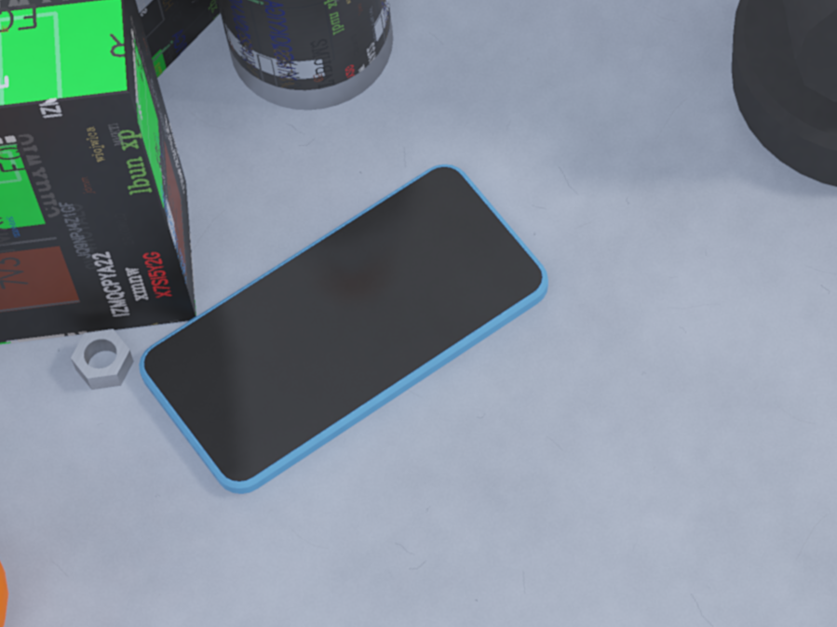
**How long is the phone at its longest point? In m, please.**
0.148m

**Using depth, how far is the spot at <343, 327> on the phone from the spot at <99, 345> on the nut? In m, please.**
0.093m

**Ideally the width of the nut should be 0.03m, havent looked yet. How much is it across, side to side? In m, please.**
0.02m

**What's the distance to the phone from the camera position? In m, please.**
1.096m

